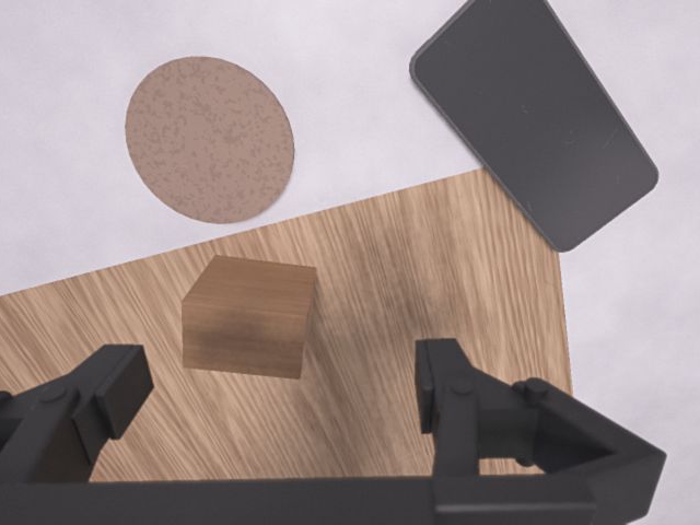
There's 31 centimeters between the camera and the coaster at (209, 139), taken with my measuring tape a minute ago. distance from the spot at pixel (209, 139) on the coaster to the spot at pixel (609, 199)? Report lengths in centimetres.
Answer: Around 28.2 centimeters
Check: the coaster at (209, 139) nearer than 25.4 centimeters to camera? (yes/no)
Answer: No
